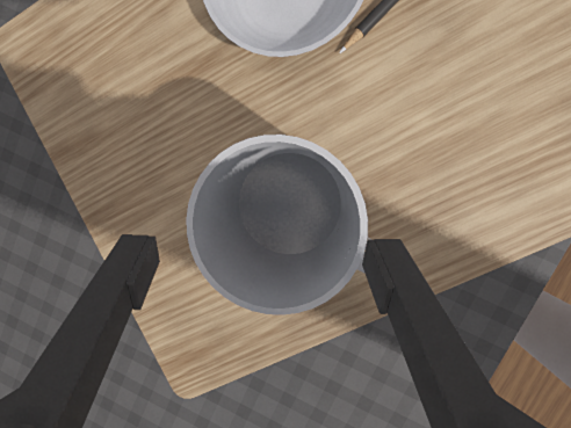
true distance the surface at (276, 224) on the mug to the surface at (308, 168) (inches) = 1.9
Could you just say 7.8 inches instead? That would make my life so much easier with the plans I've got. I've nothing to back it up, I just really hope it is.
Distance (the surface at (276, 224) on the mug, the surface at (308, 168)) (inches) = 1.9
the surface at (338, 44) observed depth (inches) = 9.4
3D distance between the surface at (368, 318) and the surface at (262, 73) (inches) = 7.8
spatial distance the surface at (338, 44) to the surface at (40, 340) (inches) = 13.5
